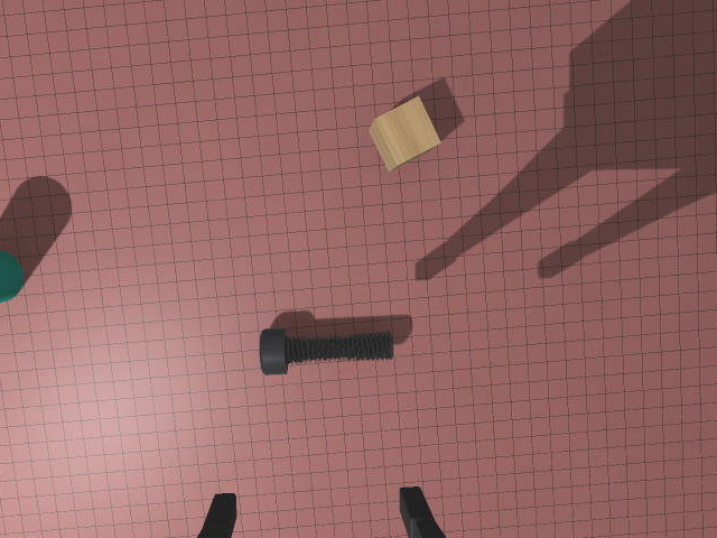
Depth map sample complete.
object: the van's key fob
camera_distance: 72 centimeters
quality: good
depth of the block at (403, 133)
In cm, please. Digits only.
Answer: 22
